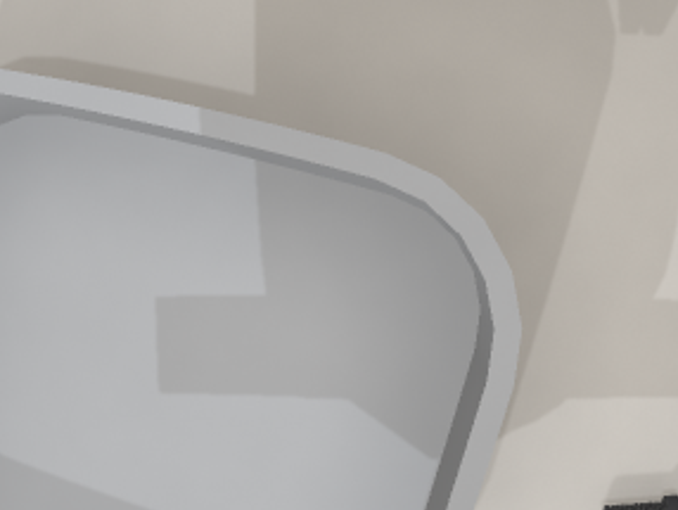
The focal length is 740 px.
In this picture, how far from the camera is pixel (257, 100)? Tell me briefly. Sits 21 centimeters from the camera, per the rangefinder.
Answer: The range from the camera to pixel (257, 100) is 21 centimeters.
